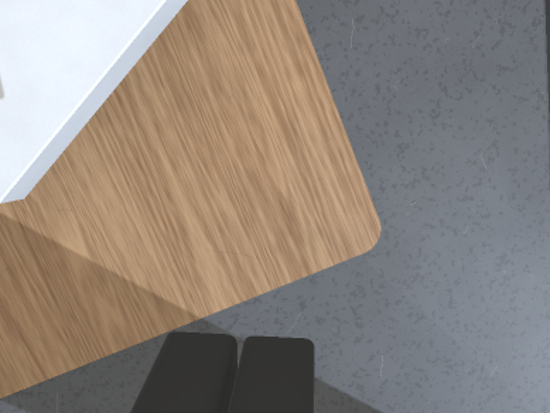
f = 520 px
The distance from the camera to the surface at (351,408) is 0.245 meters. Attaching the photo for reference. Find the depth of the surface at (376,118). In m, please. Around 0.23 meters.
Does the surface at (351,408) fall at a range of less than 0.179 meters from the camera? No.
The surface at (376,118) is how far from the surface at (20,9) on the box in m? Around 0.147 meters.
